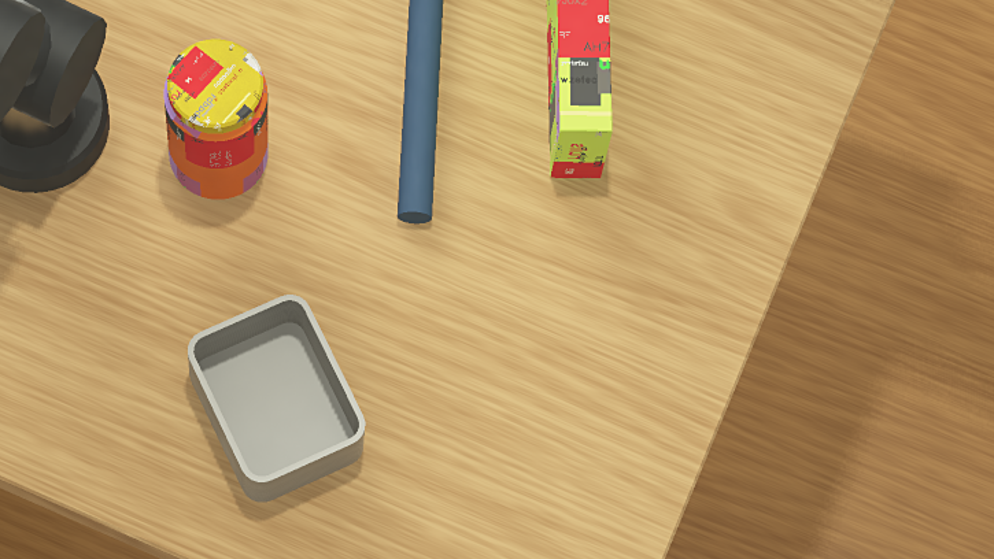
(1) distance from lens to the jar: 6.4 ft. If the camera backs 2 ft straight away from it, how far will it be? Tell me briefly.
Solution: It works out to 8.4 ft.
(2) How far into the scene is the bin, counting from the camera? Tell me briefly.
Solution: It's 6.6 ft away.
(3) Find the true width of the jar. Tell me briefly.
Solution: 0.2 ft
